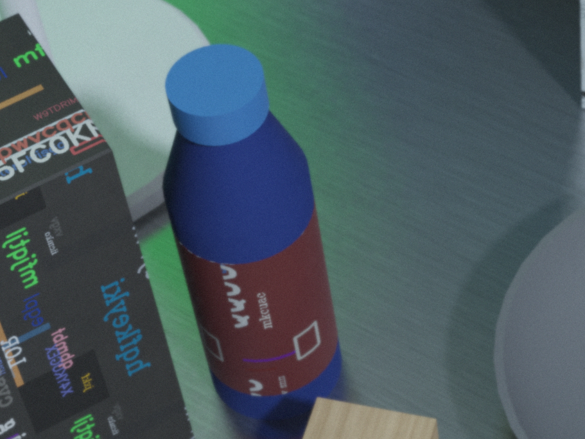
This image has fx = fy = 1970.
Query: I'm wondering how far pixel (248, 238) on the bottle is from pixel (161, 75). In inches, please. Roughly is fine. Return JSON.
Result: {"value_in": 7}
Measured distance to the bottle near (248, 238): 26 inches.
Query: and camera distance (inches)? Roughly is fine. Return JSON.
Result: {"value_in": 26}
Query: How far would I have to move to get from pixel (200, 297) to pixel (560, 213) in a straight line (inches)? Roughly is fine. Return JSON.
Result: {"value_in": 7}
